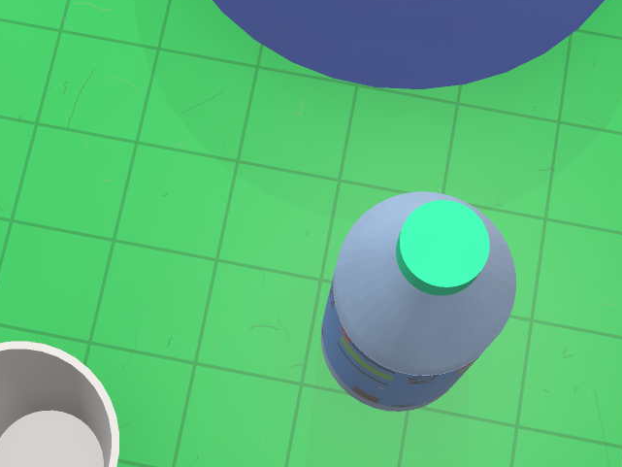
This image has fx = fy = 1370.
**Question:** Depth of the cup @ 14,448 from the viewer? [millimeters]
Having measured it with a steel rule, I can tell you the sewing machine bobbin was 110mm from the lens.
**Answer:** 599

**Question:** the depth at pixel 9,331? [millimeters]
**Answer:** 616

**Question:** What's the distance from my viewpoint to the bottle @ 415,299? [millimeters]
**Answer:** 478

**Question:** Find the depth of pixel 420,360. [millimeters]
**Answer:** 498

